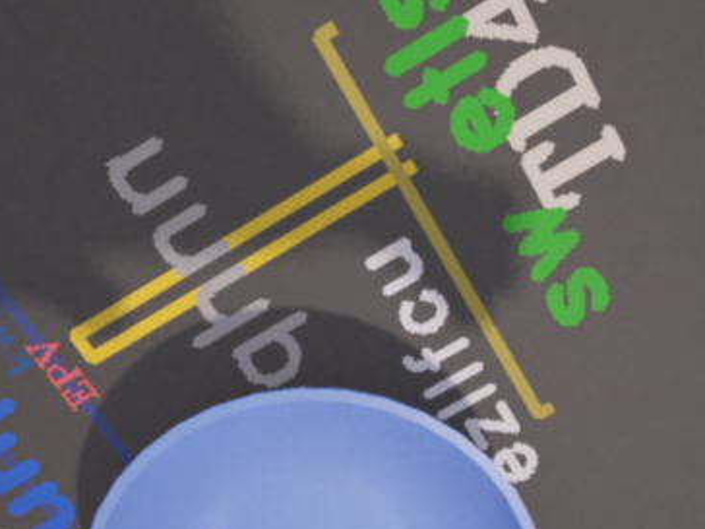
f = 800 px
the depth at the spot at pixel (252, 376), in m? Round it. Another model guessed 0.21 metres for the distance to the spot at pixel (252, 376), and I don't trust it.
0.23
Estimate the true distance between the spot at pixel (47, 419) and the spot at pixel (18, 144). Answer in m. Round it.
0.08
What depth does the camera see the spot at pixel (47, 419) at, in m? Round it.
0.24
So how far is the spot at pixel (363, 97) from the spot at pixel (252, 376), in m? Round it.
0.08
